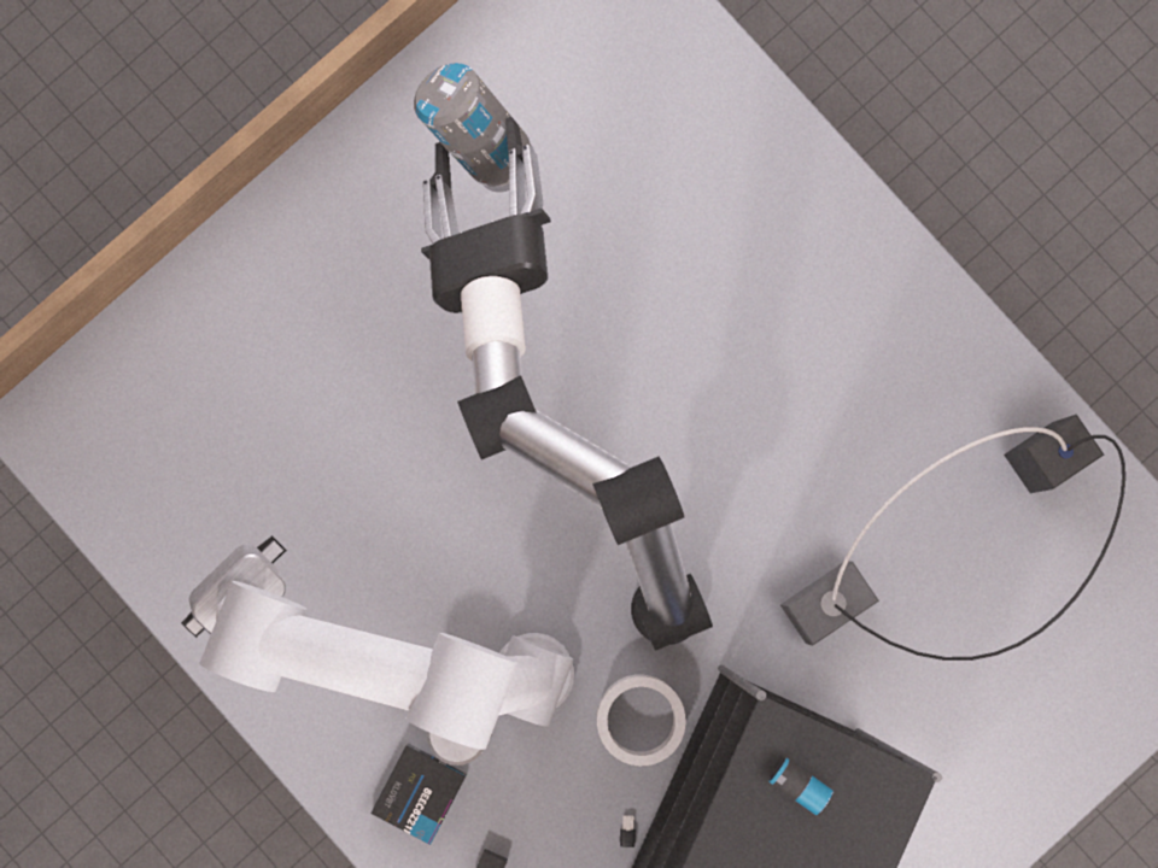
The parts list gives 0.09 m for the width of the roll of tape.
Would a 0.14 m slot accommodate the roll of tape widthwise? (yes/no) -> yes
